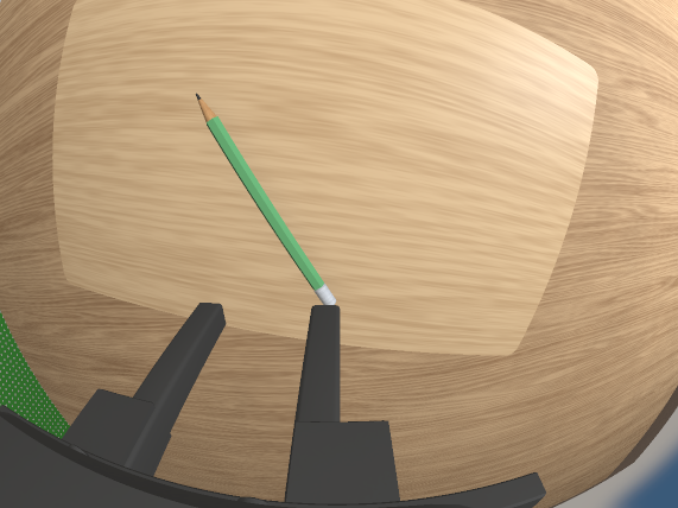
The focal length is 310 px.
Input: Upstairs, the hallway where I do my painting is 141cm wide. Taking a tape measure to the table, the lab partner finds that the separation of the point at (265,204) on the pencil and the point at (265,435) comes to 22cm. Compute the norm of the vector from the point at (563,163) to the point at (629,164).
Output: 8.3cm
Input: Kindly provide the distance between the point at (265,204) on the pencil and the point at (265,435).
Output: 22cm
